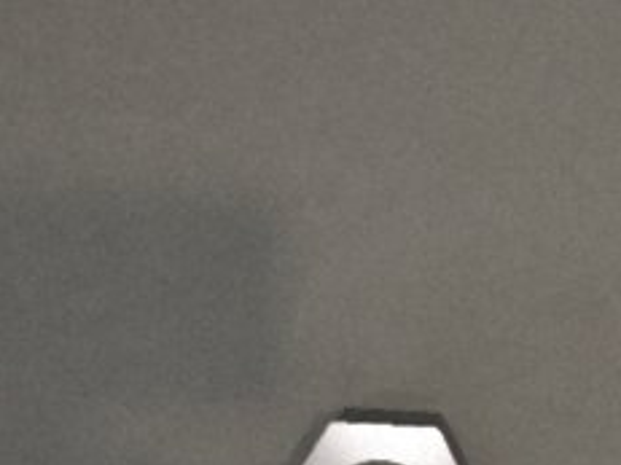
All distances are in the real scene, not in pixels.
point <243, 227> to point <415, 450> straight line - 54 millimetres
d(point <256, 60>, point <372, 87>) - 22 millimetres
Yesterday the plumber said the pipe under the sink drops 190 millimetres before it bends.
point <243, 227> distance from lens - 193 millimetres
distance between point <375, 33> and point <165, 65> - 40 millimetres
